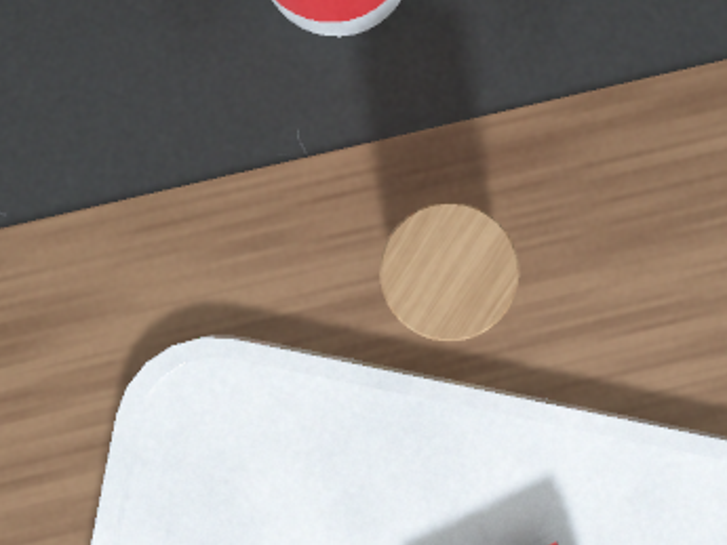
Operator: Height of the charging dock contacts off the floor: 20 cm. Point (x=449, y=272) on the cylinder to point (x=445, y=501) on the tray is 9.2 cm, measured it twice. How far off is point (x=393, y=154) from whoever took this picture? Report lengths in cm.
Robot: 25.8
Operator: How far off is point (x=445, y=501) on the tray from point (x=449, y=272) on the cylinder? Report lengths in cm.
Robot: 9.2
